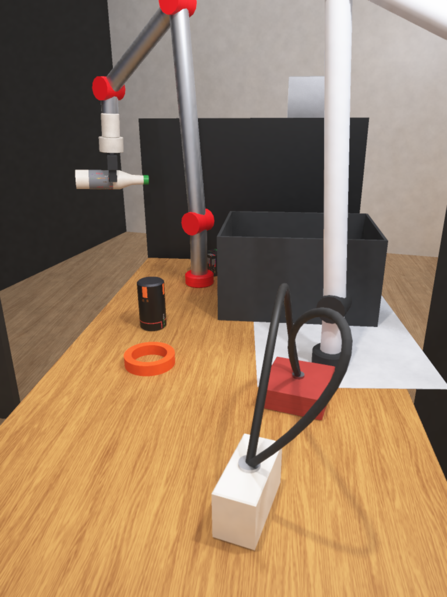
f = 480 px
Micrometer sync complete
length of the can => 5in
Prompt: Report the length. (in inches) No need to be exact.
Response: 5in

